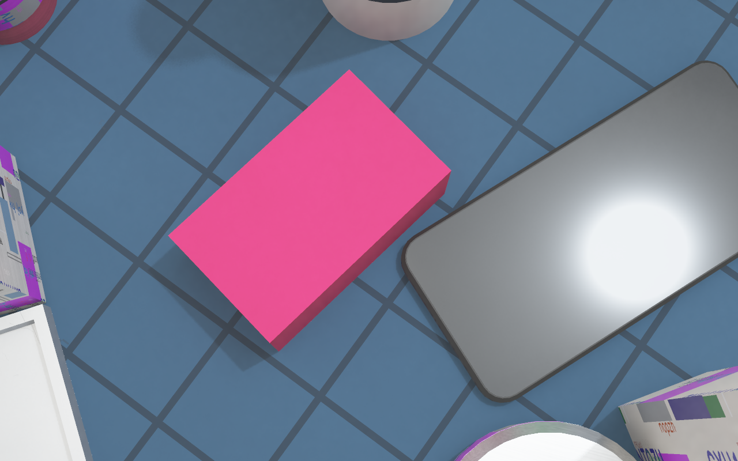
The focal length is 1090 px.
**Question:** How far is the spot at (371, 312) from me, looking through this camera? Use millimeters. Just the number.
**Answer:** 432

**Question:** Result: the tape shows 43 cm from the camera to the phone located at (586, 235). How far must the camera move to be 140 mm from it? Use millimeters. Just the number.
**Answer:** 290

